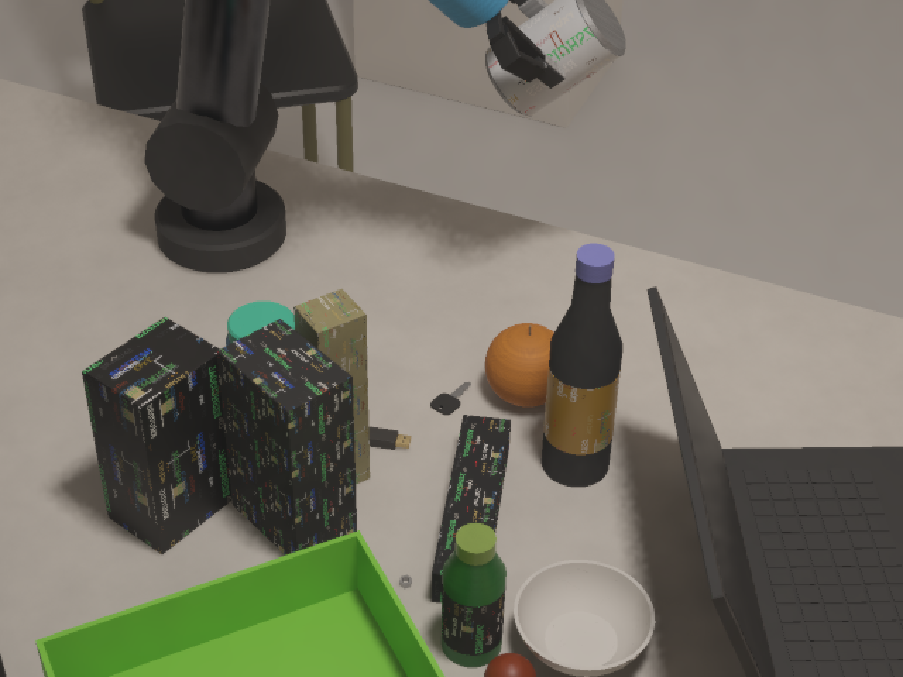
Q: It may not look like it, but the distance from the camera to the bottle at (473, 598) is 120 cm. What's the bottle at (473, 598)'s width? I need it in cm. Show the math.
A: Distance = 120.0 cm, as given
Endpoints: (442, 595), (504, 595)
Size in the image = 504 - 442 = 62 px
Focal length ≈ 1540 px
True size = distance × size in the image / focal length = 120.0 × 62 / 1540 = 4.8 cm
